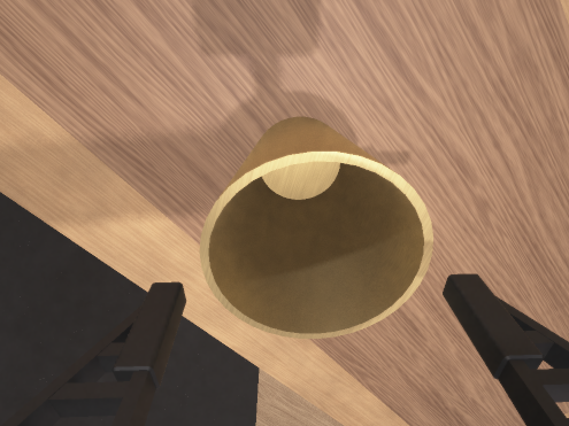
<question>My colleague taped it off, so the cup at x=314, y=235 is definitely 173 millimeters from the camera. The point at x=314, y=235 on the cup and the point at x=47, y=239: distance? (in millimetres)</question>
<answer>I get 629 millimeters.</answer>
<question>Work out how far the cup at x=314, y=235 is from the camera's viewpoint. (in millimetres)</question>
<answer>173 millimeters from the camera.</answer>
